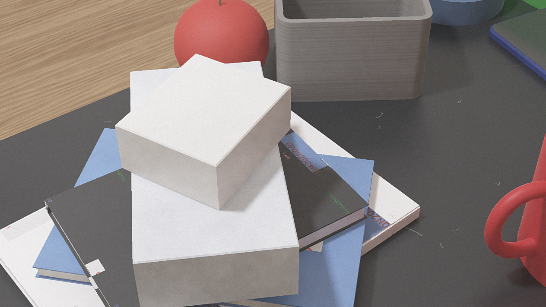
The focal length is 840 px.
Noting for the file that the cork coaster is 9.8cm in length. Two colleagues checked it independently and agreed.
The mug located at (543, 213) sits 50cm from the camera.
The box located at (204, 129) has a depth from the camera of 46.7cm.
